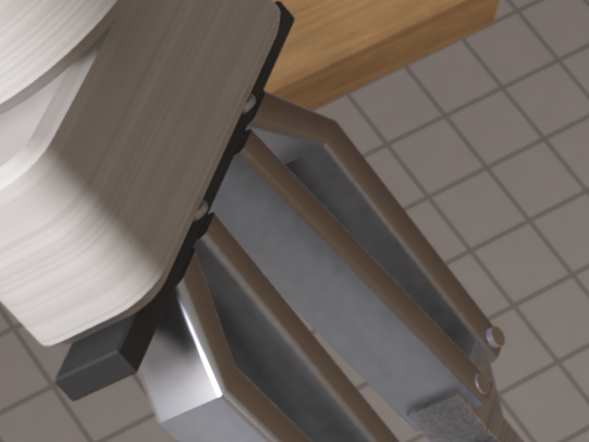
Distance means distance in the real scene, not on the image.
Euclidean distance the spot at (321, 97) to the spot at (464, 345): 0.427 m.
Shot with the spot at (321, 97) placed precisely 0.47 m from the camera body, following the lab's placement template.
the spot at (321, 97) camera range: 0.47 m.
